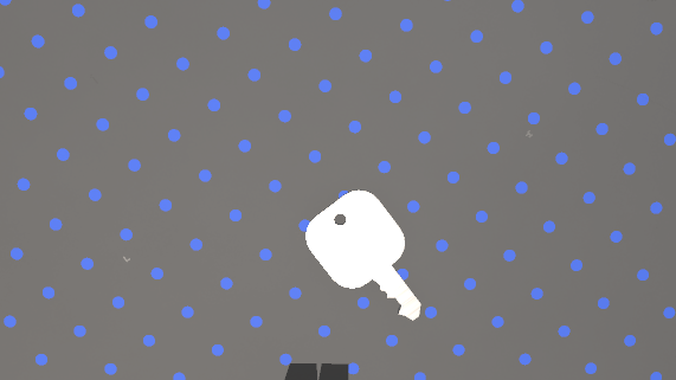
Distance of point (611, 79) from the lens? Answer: That's 131 mm.
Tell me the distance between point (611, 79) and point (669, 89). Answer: 20 mm
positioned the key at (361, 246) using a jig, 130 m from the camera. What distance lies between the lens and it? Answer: Roughly 133 mm. The 130 m figure must have the wrong number or unit.
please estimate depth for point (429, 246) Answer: Maybe 137 mm.
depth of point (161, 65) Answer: That's 134 mm.
